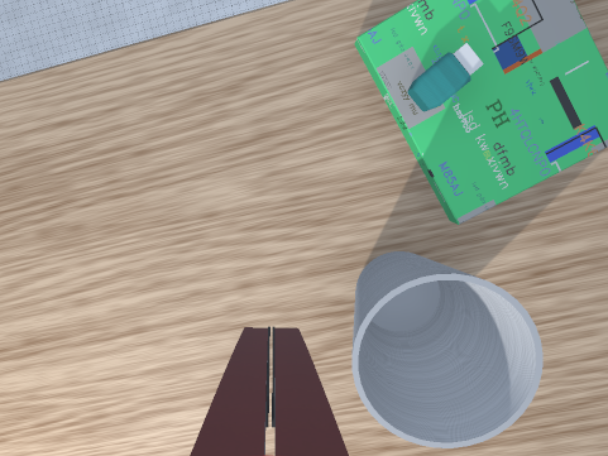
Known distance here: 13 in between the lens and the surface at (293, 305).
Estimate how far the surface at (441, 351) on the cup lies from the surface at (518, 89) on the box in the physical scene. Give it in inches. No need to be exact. 7
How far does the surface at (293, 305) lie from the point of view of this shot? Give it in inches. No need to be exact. 13
